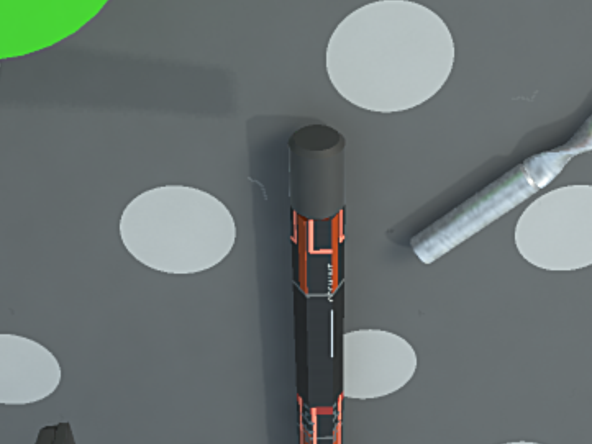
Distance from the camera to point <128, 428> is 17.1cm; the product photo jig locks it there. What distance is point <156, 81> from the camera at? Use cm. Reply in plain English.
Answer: 12.8 centimetres.
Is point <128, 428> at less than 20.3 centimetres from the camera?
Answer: yep
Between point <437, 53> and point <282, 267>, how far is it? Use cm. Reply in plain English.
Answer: 4.1 centimetres
